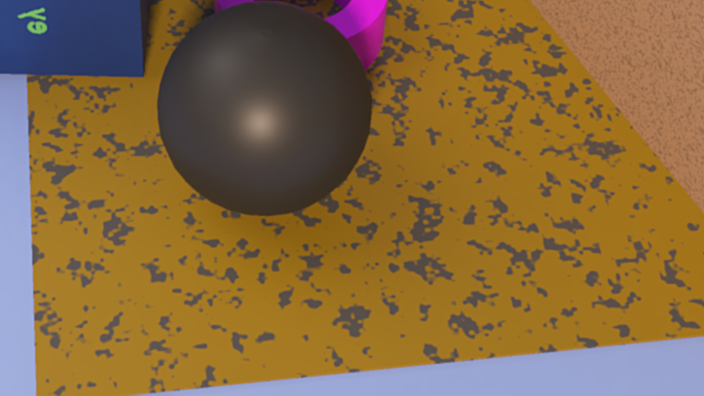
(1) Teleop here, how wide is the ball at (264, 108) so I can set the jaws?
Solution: The ball at (264, 108): about 0.055m.
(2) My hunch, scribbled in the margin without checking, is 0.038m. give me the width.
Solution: About 0.055m across.
